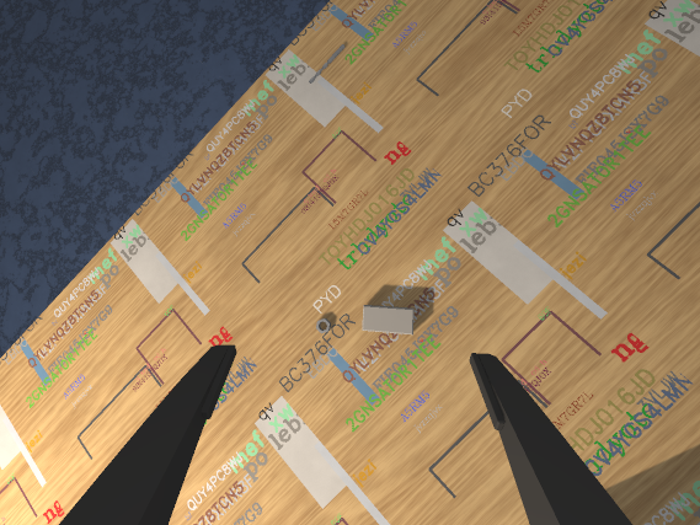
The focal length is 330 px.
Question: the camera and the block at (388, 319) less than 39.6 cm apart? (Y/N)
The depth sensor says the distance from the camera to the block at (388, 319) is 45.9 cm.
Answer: N.

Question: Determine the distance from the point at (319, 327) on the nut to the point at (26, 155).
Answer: Approximately 203.3 cm.

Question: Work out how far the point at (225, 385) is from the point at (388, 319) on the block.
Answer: Approximately 28.2 cm.

